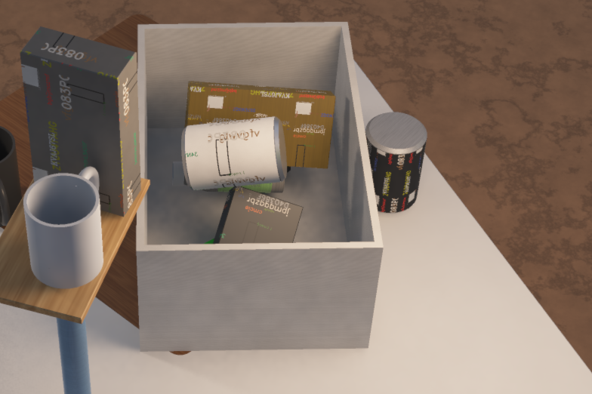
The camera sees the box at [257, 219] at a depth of 1.6 metres.
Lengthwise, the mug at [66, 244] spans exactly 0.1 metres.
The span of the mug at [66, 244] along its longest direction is 0.1 metres.
